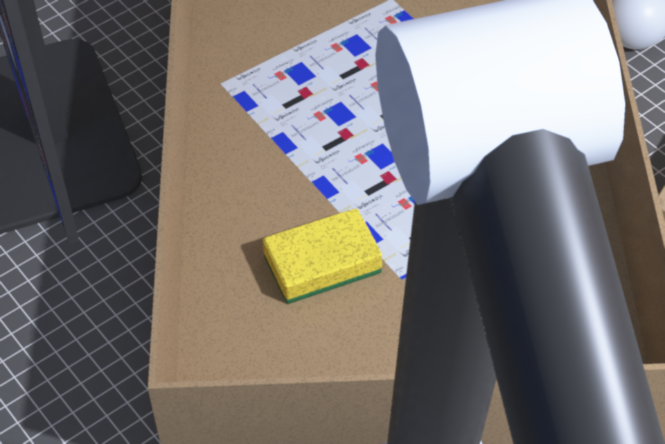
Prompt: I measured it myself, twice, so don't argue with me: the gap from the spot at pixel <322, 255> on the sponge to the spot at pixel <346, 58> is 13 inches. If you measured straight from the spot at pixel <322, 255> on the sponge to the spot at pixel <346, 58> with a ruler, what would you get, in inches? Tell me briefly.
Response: Straight line: 13 inches.

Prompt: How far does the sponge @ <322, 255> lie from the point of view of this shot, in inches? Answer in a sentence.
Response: That's 57 inches.

